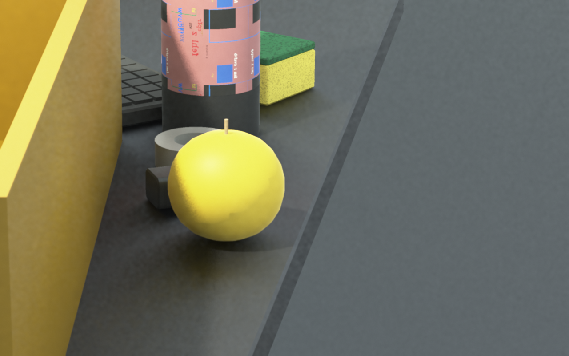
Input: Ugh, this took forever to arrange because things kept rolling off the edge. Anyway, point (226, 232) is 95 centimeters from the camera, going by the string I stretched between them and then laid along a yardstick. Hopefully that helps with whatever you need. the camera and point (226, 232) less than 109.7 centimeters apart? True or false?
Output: True
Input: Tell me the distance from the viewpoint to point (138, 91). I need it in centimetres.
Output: About 116.5 centimeters
